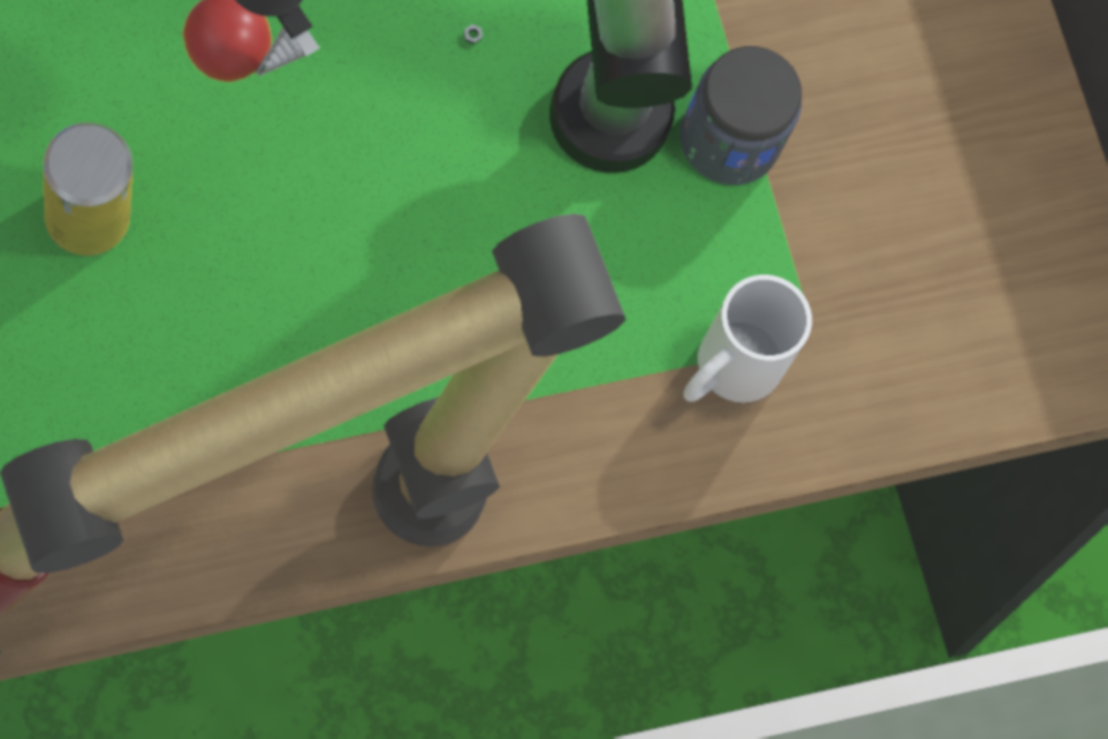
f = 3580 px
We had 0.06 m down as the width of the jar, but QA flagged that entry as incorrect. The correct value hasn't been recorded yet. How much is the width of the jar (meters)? 0.08 m
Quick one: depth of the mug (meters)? 2.73 m
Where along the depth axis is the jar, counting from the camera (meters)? 2.68 m
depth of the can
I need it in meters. 2.64 m
